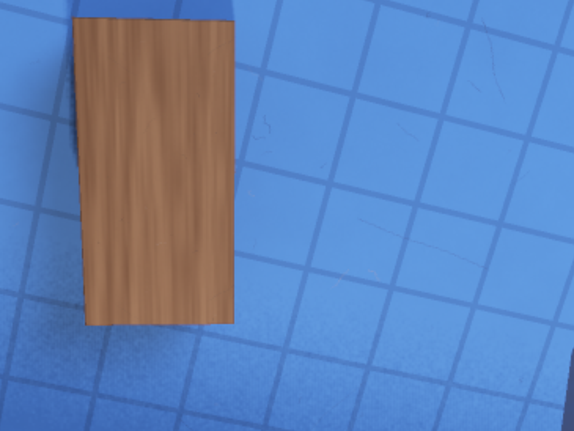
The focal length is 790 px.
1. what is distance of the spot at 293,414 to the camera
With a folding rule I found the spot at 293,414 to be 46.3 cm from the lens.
46.3 cm
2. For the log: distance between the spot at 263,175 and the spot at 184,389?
13.2 cm
